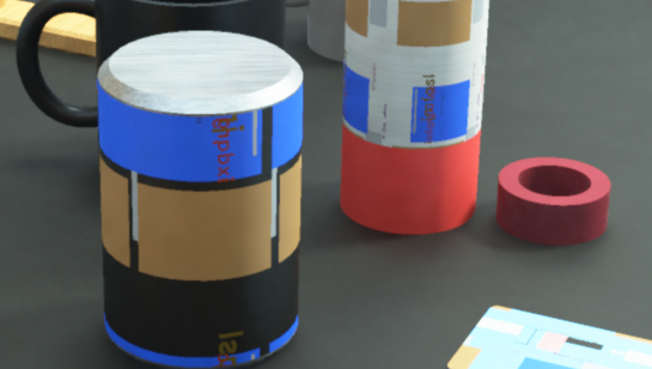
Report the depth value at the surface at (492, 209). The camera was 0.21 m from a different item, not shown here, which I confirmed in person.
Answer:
approx. 0.832 m
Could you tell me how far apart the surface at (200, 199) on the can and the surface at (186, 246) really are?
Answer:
approx. 0.019 m
